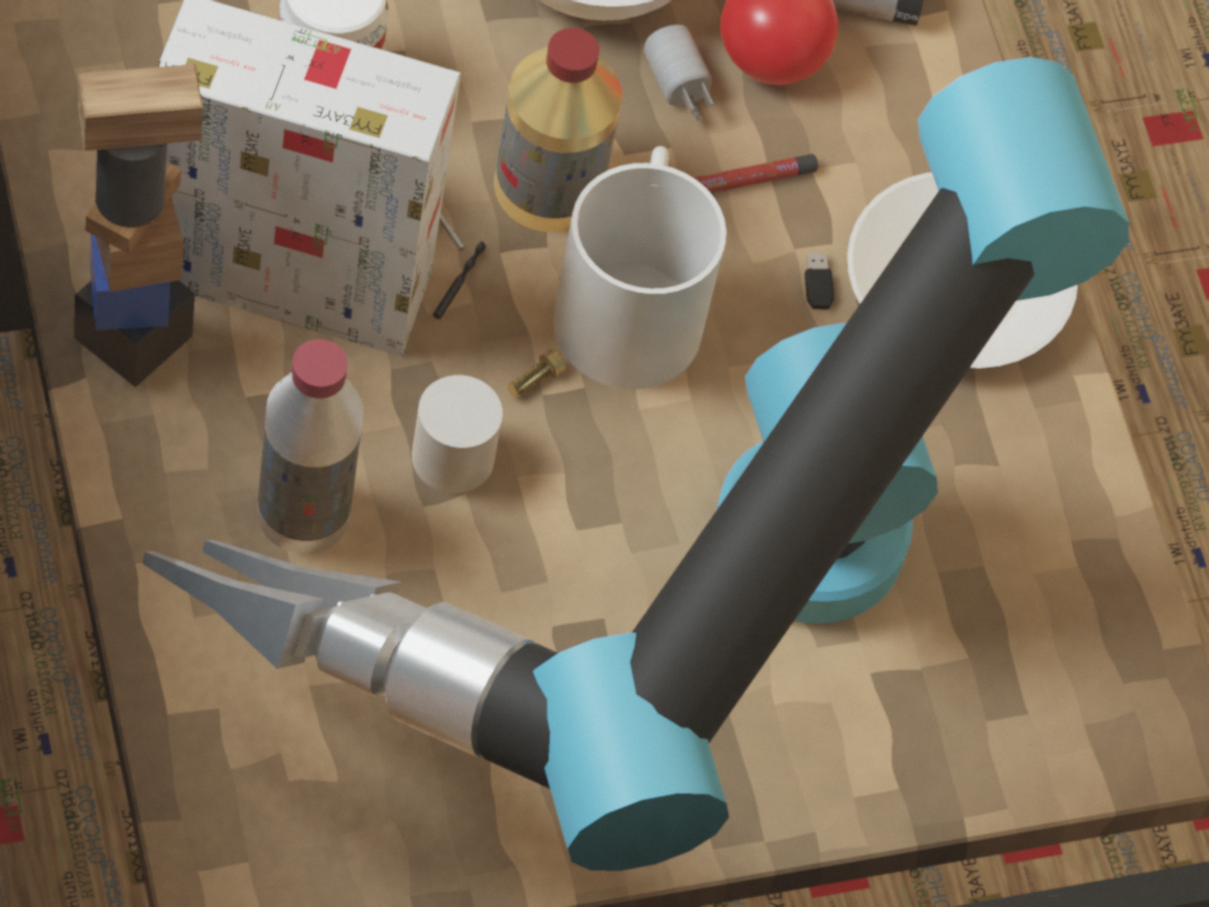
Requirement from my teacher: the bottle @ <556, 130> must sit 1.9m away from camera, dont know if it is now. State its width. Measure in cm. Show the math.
Distance: about 265.0 cm
Edges: (504, 118), (612, 140)
Span in pixels = sqrt((612 - 504)^2 + (140 - 118)^2) = 110 px
Focal length: about 4510 px
Actual span = distance * span in pixels / focal length = 265.0 * 110 / 4510 = 6.5 cm
